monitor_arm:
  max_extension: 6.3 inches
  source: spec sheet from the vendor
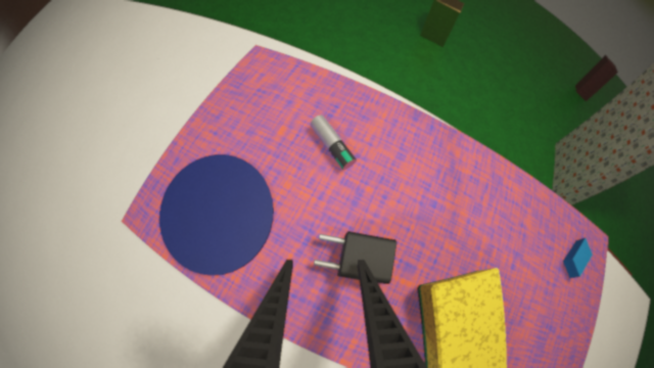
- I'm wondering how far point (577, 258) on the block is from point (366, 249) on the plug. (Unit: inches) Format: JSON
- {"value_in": 9.5}
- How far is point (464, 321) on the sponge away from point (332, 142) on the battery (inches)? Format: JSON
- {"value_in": 6.7}
